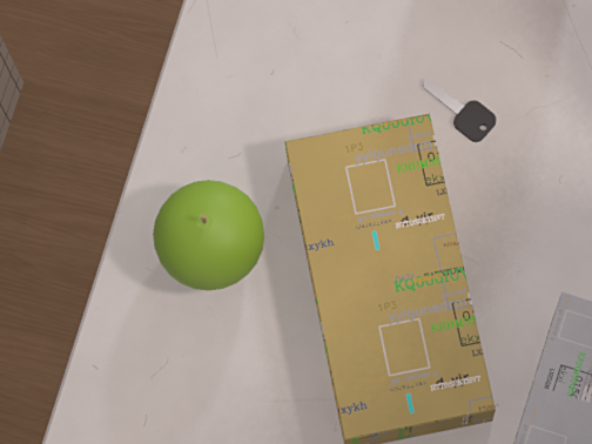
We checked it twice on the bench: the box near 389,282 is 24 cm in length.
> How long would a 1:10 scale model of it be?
2.4 cm
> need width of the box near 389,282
about 11.3 cm
